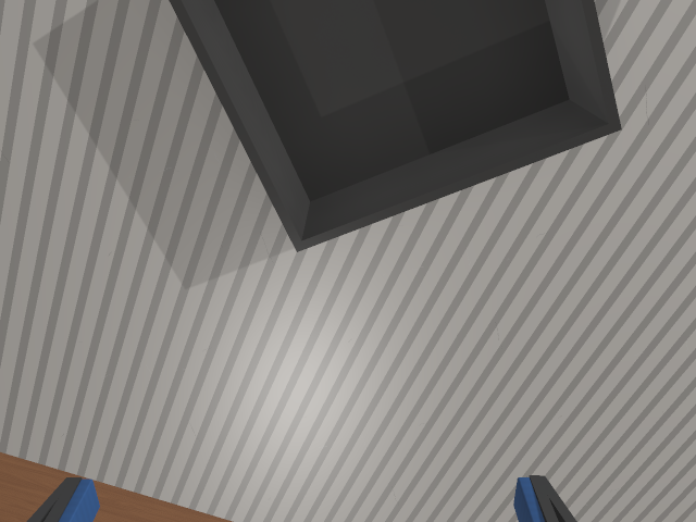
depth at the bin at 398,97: 12.4 inches
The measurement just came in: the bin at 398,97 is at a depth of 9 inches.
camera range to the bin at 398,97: 9 inches
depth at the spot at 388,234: 10.1 inches
